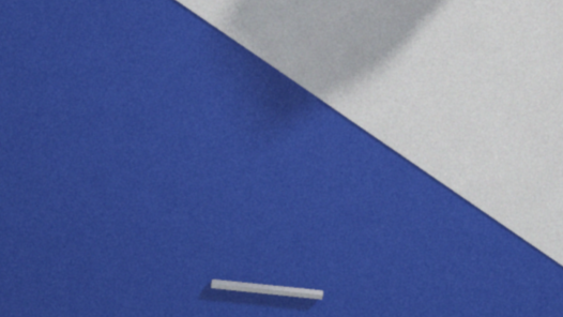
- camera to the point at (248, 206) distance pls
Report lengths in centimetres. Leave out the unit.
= 17.7
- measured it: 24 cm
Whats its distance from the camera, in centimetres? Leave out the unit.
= 24
